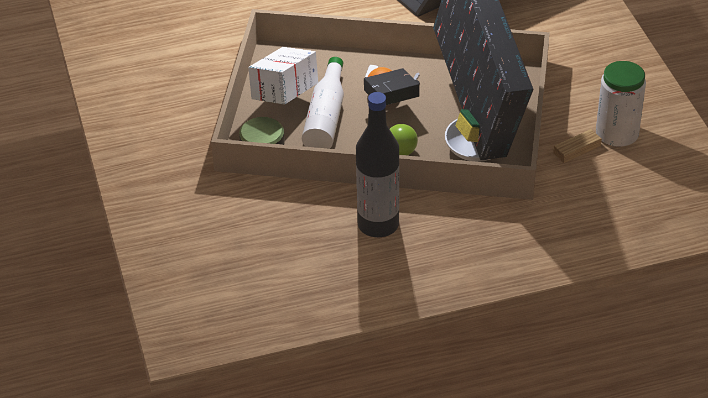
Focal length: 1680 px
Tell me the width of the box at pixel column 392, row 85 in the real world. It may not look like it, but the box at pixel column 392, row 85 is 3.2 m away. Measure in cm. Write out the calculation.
Distance from the camera: about 320.0 cm (from the question)
Opposite edges: (367, 93), (416, 81)
Size in pixels = sqrt((416 - 367)^2 + (93 - 81)^2) = 50 px
True size = distance from the camera * size in pixels / focal length = 320.0 * 50 / 1680 = 9.5 cm
